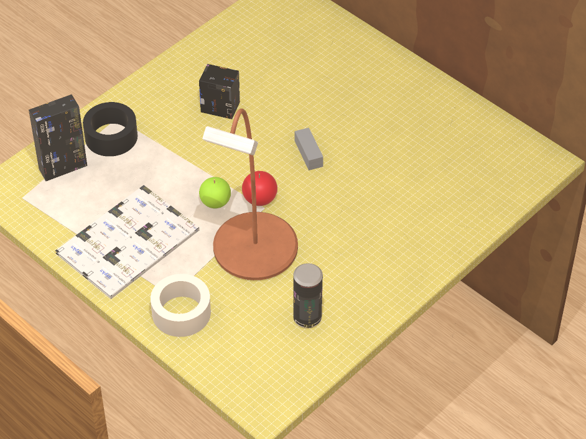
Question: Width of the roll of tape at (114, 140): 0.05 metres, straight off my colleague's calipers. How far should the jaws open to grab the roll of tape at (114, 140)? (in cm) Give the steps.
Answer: Real span ≈ 5.0 cm (from the question)
So the width is 5.0 cm.
